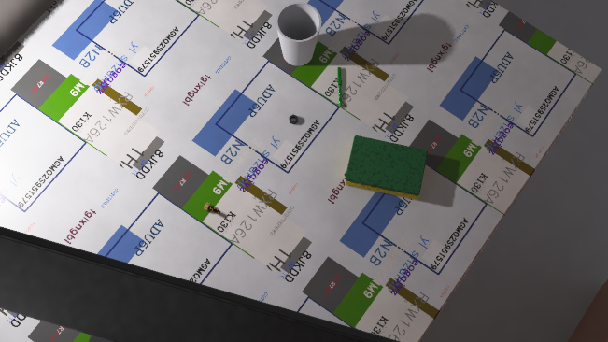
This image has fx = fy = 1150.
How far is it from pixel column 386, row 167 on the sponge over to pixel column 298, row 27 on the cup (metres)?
about 0.26 m
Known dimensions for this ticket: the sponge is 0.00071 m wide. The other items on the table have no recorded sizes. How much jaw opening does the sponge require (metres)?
Roughly 0.08 m. The 0.00071 m figure must have the wrong number or unit.
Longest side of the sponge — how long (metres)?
about 0.11 m
